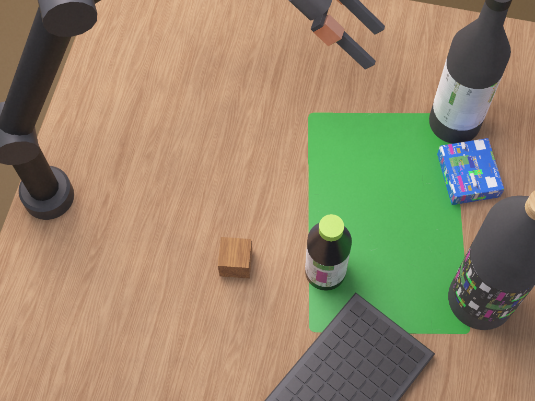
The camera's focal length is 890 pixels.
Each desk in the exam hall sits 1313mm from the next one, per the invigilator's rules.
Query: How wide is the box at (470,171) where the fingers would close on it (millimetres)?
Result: Somewhere near 75mm.
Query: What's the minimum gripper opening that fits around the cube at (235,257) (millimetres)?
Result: I'd say 43mm.
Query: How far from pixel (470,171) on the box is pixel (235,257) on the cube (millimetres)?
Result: Around 352mm.
